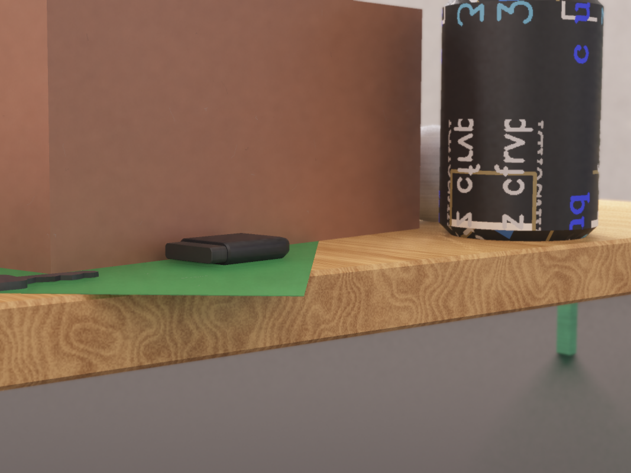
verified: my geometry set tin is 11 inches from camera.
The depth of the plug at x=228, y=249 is 20 inches.
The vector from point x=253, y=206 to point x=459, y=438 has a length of 89.8 inches.
